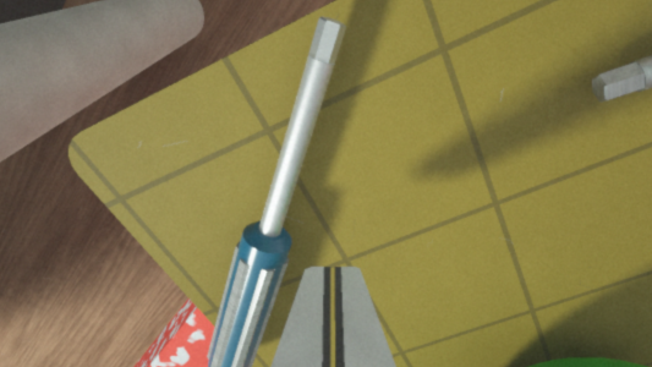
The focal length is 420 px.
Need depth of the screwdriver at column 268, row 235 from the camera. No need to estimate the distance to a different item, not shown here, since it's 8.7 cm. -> 13.7 cm.
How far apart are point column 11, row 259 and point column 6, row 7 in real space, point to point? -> 66.3 cm.
